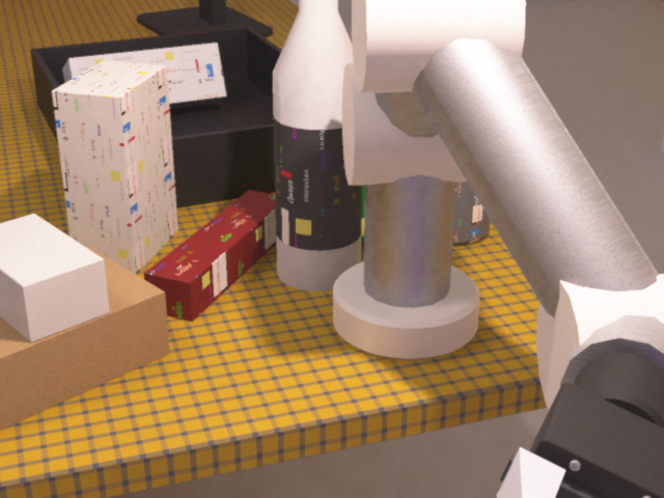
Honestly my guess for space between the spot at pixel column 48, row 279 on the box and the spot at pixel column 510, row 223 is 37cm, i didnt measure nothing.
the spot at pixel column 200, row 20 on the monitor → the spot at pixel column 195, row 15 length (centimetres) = 3.9
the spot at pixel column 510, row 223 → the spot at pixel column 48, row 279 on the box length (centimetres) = 31.7
